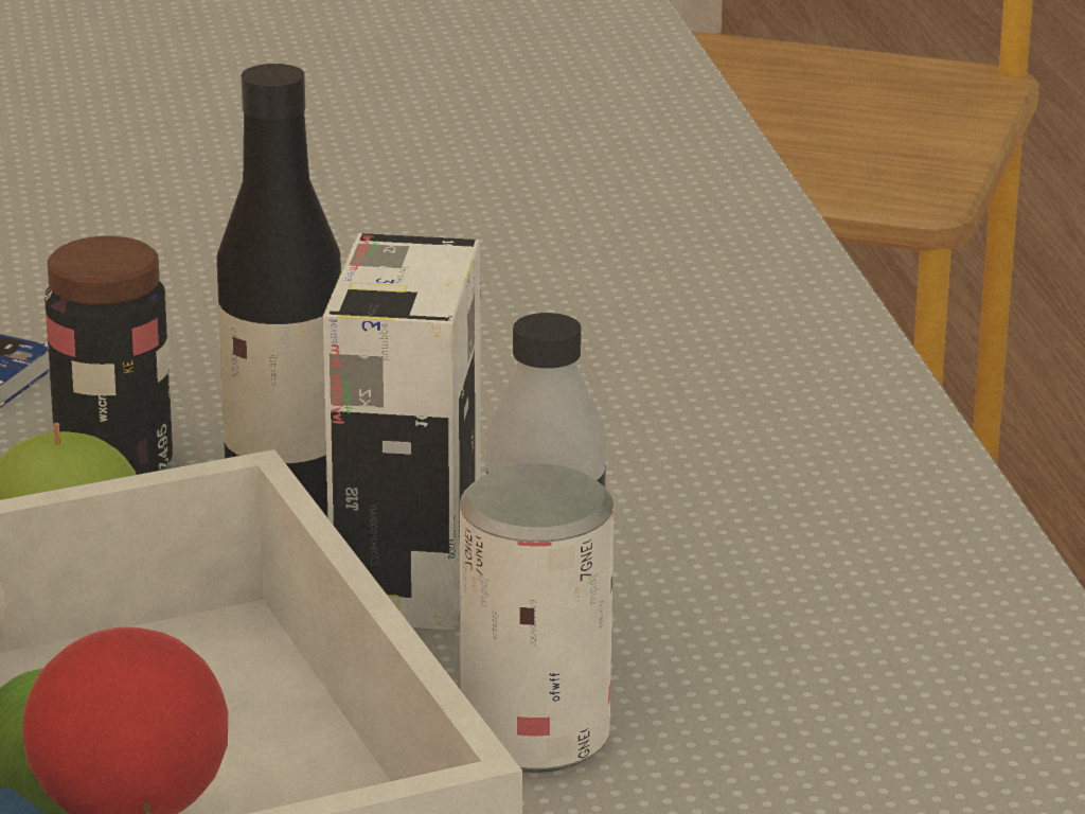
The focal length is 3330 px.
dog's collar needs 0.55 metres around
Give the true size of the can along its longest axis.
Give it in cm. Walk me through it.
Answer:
Depth ≈ 144.7 cm
Endpoints: (536, 464), (536, 772)
Size in the image = 772 - 464 = 308 px
True size = depth · size in the image / focal length = 144.7 · 308 / 3330 = 13.4 cm
